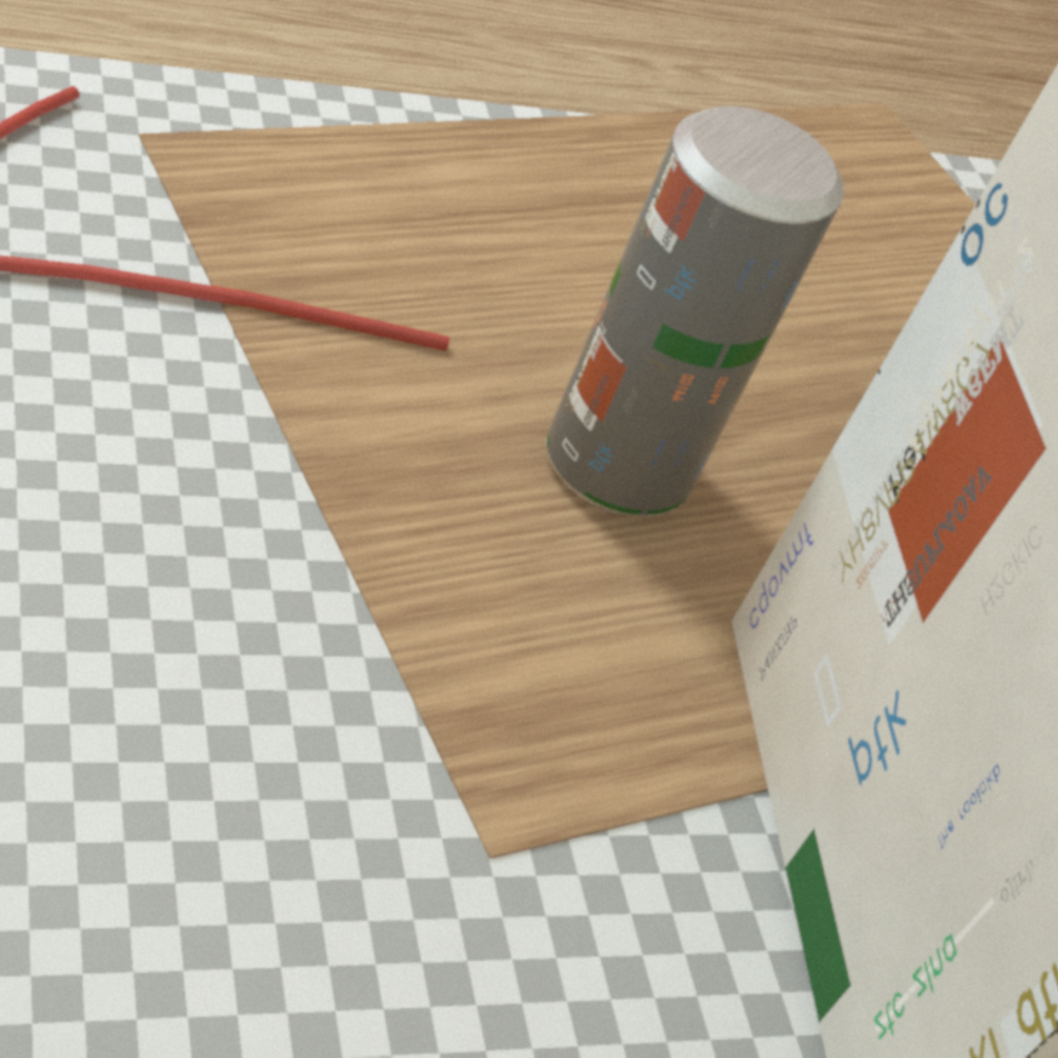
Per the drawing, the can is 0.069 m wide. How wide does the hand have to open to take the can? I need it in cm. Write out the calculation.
True span ≈ 6.9 cm, as given
No estimate is needed, so the answer is 6.9 cm.
